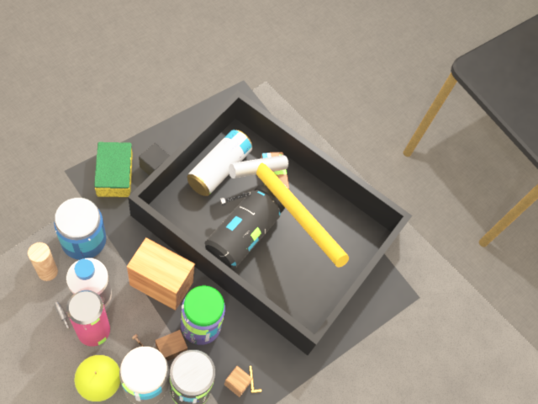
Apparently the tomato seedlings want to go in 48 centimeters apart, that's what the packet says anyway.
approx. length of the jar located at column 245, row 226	14.9 centimeters.
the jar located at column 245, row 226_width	6.7 centimeters.
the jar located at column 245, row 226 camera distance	114.5 centimeters.
